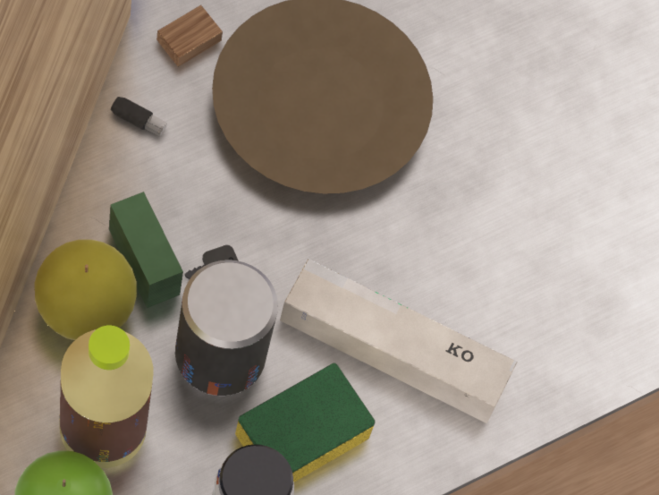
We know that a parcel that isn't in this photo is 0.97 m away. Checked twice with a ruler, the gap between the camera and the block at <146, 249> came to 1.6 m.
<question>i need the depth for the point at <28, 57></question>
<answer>1.35 m.</answer>
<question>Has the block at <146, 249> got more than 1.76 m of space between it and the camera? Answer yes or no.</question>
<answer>No.</answer>
